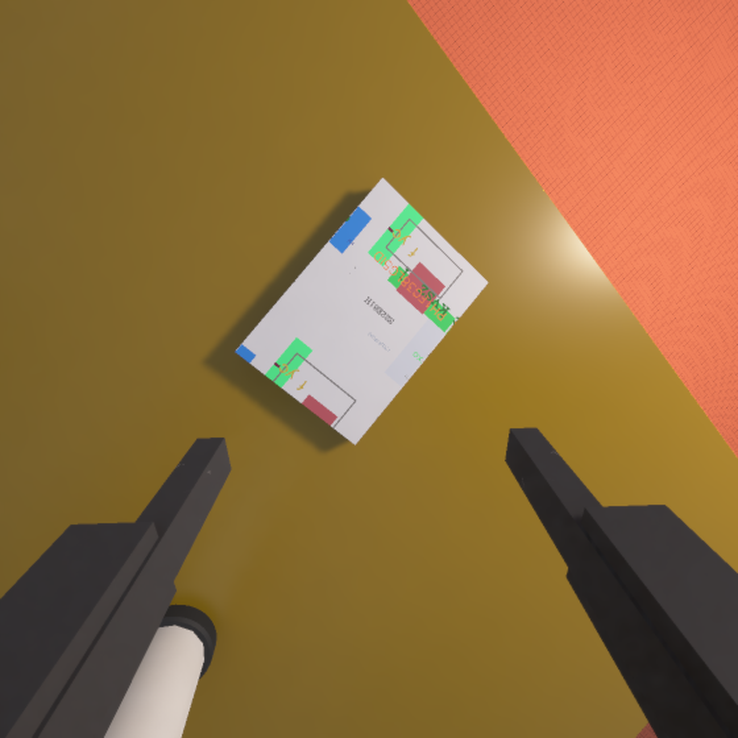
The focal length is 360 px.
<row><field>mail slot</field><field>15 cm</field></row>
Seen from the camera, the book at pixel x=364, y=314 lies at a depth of 38.1 cm.
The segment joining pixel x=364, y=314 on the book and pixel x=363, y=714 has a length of 50.1 cm.
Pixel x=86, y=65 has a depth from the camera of 33.3 cm.
